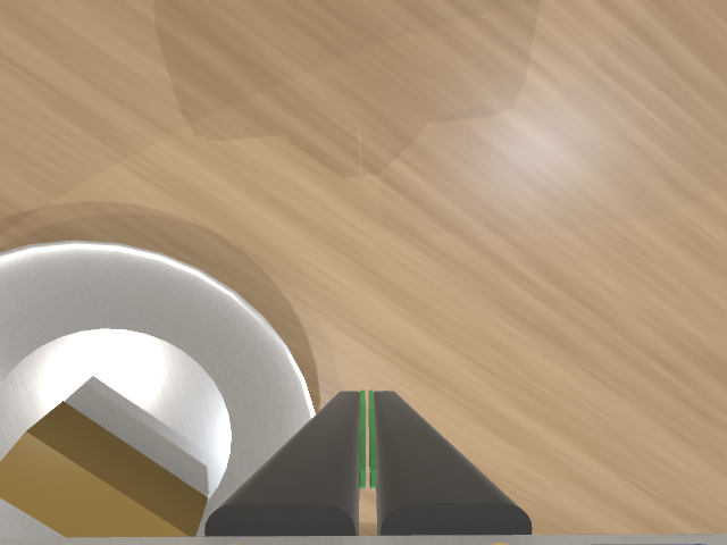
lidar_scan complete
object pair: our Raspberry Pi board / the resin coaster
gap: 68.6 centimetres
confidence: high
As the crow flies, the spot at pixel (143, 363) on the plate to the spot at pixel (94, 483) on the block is 4.6 centimetres.
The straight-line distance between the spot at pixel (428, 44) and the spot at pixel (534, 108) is 5.4 centimetres.
